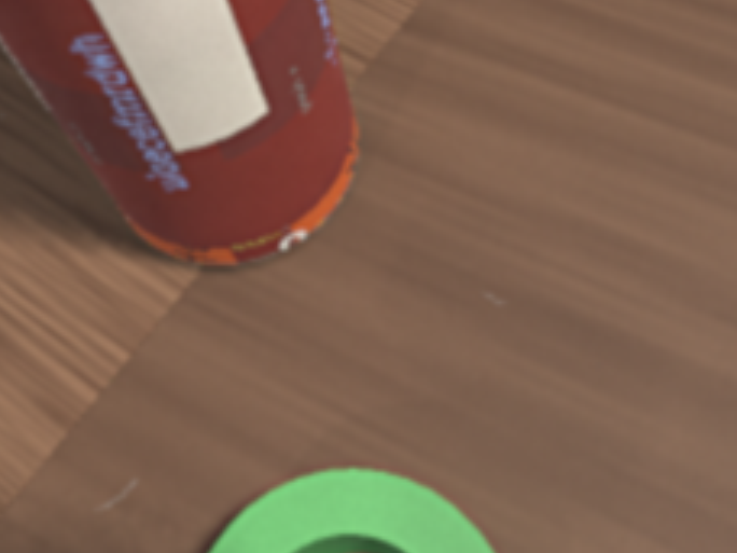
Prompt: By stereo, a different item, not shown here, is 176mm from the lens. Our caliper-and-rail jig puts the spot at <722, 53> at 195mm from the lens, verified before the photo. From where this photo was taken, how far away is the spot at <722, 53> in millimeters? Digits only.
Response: 195

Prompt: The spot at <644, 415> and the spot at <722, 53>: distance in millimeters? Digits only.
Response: 69

